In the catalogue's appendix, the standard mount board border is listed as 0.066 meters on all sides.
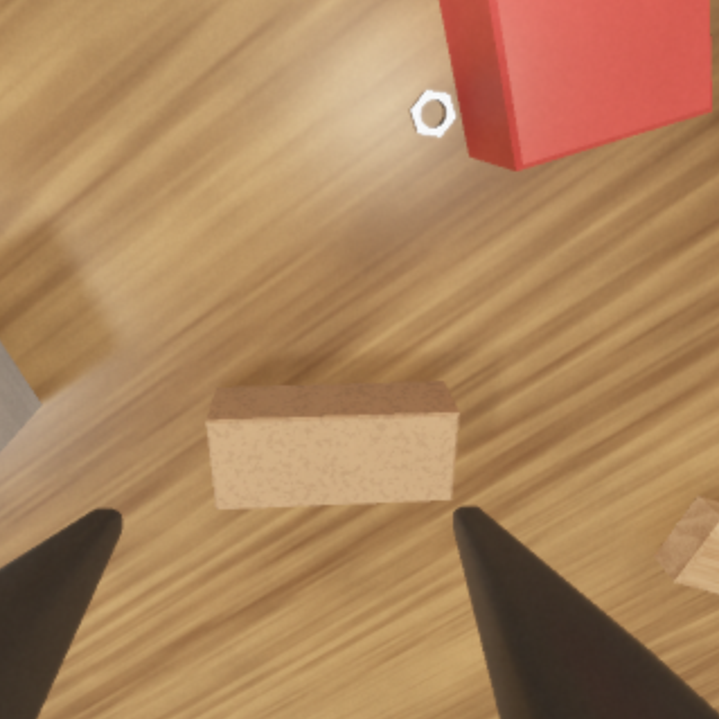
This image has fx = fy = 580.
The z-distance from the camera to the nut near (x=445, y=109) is 0.145 meters.
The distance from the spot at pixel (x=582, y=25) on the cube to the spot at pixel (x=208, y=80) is 0.085 meters.
